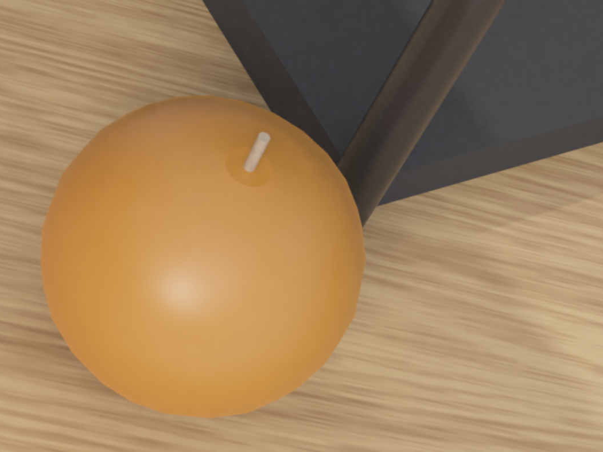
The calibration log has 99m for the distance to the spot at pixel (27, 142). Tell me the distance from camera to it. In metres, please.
I think there's been a mix-up: it looks like 0.389m, not 99m.
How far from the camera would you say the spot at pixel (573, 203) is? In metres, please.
~0.444m.
